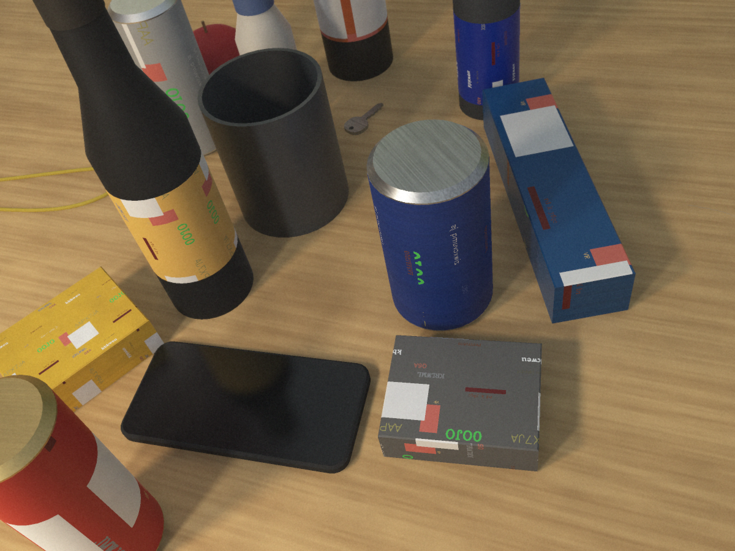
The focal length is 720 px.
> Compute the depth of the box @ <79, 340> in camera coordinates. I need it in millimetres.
About 463mm.
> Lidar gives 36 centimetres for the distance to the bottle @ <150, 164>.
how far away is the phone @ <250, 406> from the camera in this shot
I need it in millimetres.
About 401mm.
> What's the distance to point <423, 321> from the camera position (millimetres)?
About 414mm.
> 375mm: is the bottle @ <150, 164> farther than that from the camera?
No.
